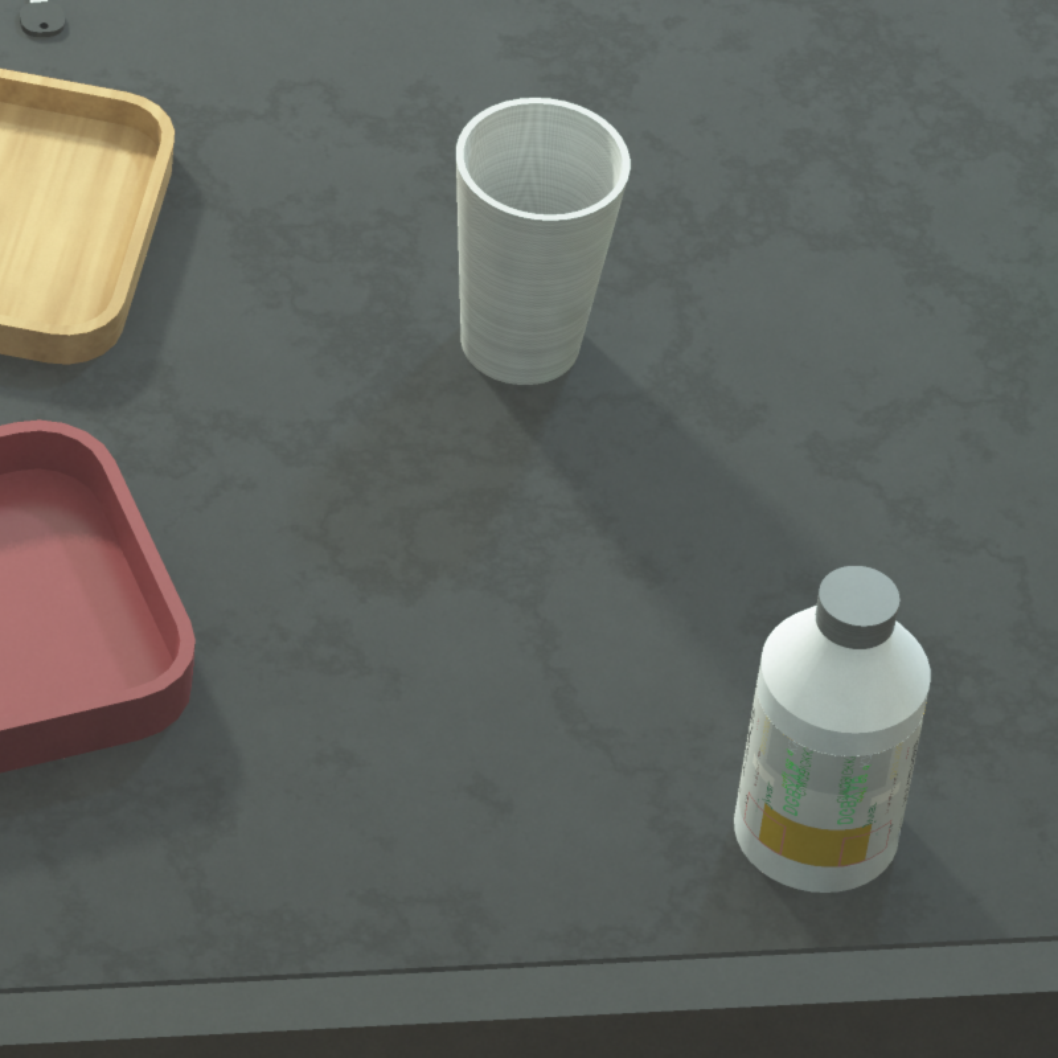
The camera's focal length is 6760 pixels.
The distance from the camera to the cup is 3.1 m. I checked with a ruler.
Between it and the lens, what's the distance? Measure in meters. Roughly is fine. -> 3.1 m
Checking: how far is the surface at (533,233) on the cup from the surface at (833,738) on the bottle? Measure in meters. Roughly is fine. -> 0.3 m
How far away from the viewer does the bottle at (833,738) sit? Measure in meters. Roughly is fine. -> 2.9 m
